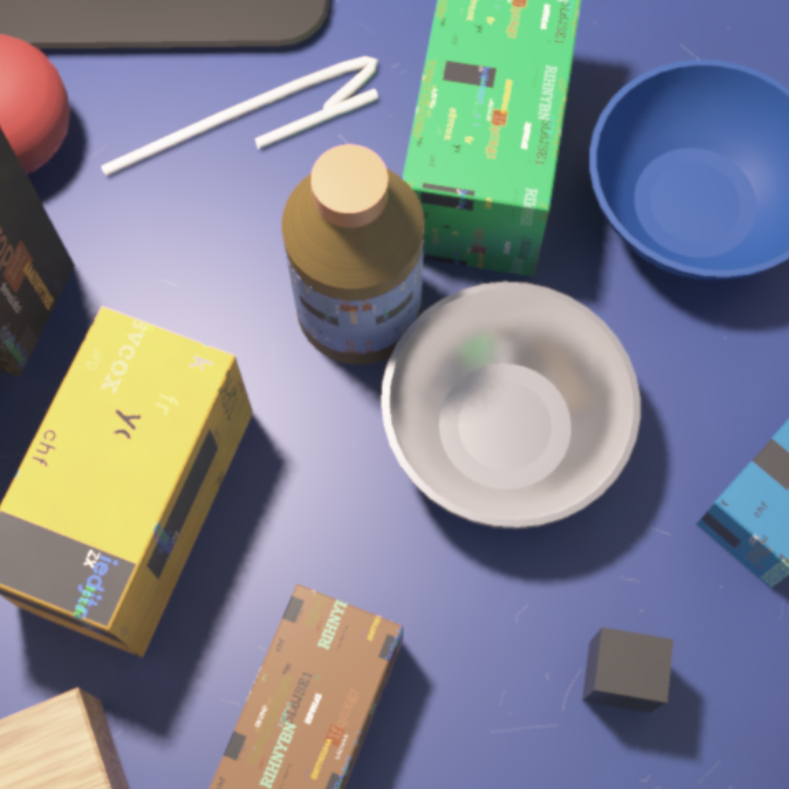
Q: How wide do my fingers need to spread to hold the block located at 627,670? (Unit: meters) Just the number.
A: 0.033
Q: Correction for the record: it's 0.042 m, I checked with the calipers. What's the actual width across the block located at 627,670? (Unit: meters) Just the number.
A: 0.042
